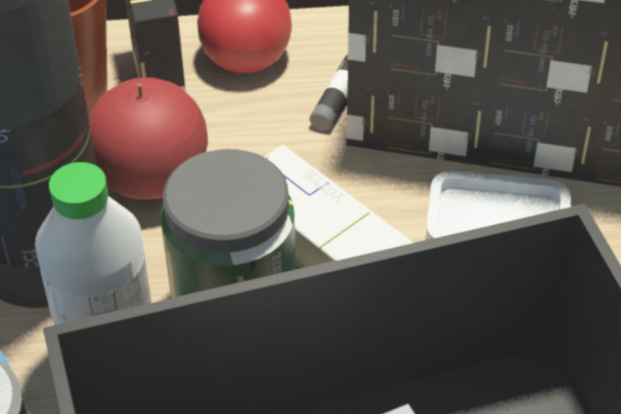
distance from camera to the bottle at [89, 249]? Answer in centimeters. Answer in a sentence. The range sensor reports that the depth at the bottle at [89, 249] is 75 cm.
The bottle at [89, 249] sits 75 cm from the camera.

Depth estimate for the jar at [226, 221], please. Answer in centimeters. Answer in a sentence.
The depth of the jar at [226, 221] is 79 cm.

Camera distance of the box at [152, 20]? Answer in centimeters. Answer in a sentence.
Seen from the camera, the box at [152, 20] lies at a depth of 94 cm.

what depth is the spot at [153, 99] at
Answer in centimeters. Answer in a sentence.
The spot at [153, 99] is at a depth of 90 cm.

